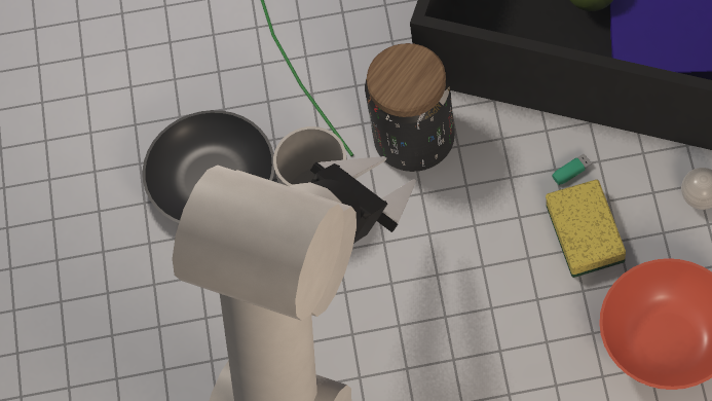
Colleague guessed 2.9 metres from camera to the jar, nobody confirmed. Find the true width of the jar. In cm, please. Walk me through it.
Depth ≈ 195.2 cm
Opposite edges: (369, 114), (451, 100)
Span in pixels = √((451 − 369)² + (114 − 100)²) = 83 px
Focal length ≈ 1980 px
Real span = depth × span in pixels ÷ focal length = 195.2 × 83 ÷ 1980 = 8.2 cm
